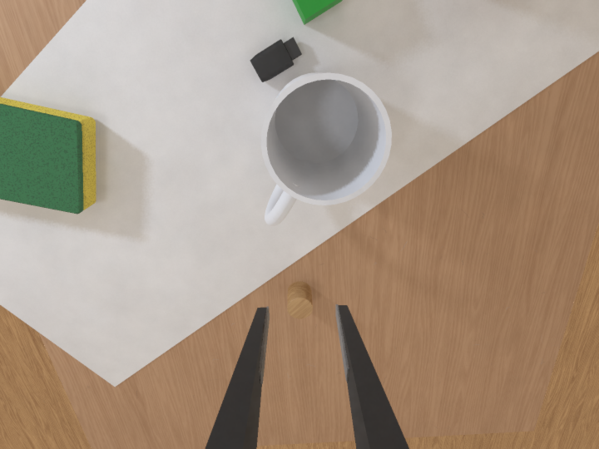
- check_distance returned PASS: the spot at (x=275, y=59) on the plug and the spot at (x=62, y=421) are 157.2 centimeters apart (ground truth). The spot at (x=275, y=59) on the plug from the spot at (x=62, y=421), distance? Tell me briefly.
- Straight line: 157.2 centimeters.
